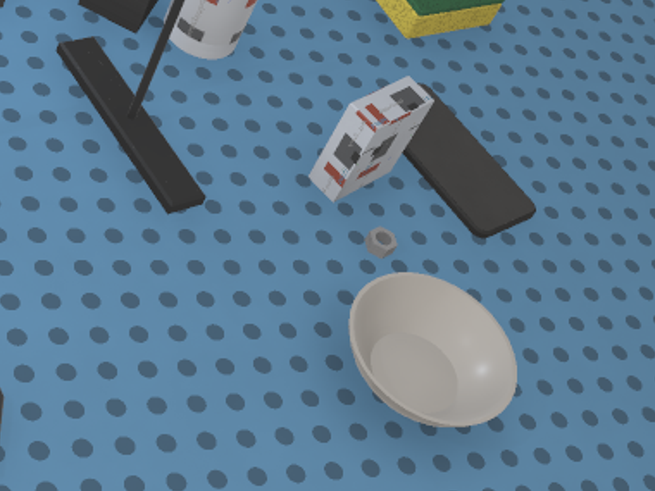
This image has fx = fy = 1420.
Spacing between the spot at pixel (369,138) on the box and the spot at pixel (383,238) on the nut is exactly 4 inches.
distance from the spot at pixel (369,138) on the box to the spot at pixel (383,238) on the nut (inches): 4
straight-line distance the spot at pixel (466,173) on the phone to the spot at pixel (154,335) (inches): 15.8
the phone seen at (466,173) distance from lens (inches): 54.7
